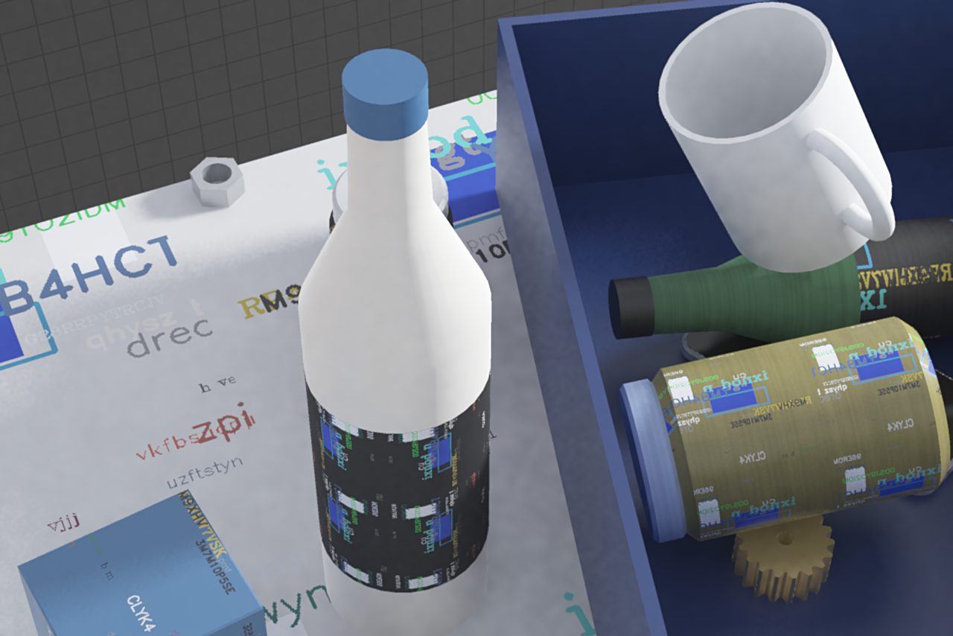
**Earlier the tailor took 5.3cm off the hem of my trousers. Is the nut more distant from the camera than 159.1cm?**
No

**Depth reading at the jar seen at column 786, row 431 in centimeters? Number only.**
82.5

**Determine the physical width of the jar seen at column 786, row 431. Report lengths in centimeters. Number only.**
7.8

